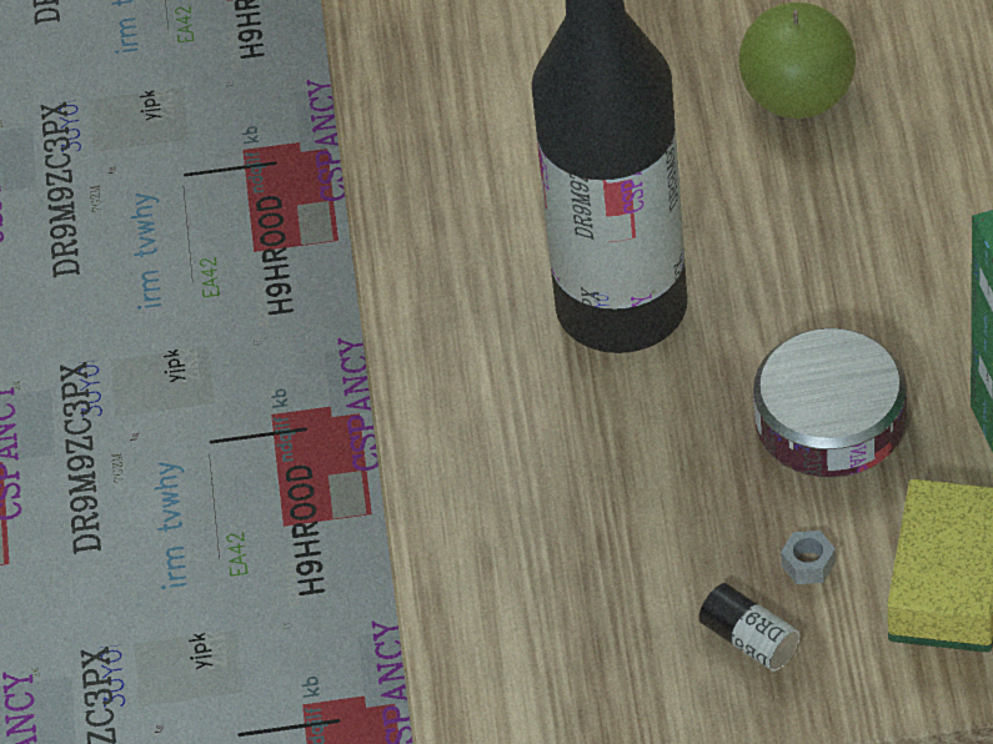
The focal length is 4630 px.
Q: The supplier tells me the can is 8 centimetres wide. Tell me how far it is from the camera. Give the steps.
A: Physical size ≈ 8.0 cm, as given
Opposite edges: (753, 403), (906, 403)
Apparent size = 906 − 753 = 153 px
Depth = focal length × physical size / apparent size = 4630 × 8.0 / 153 = 242.1 cm
